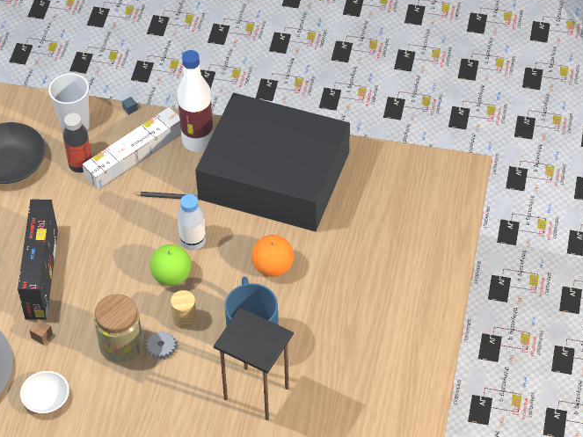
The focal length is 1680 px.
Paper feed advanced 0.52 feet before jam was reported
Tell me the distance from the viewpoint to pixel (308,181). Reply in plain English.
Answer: I'd say 10 feet.
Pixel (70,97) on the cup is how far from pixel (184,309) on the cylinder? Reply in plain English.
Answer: 2 feet or so.
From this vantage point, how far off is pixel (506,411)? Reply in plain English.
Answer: 12 feet from the camera.
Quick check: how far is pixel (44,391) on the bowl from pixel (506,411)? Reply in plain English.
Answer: Approximately 4 feet.
